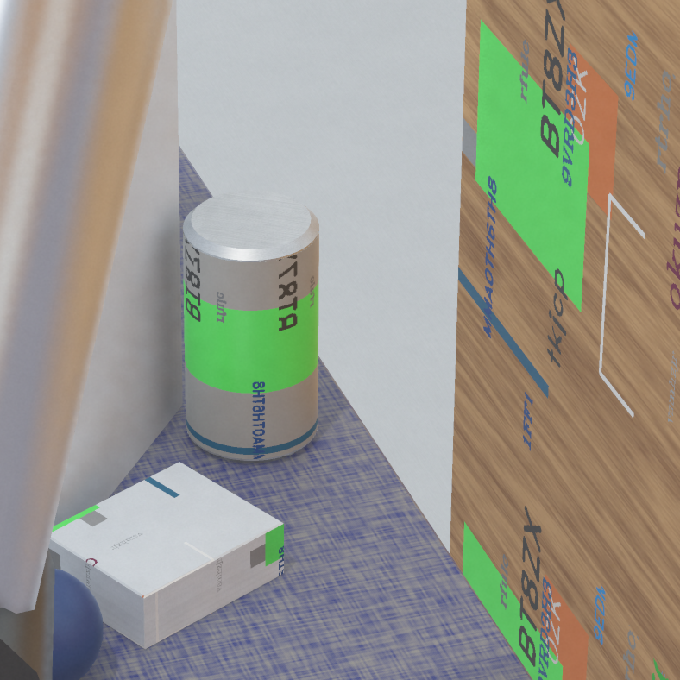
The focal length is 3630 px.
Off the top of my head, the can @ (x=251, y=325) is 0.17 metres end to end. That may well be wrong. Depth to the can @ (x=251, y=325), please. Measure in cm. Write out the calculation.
True size ≈ 13.4 cm
Edge pixels: (251, 190), (251, 462)
Size in the image = 462 - 190 = 272 px
Distance = focal length * true size / size in the image = 3630 * 13.4 / 272 = 178.8 cm
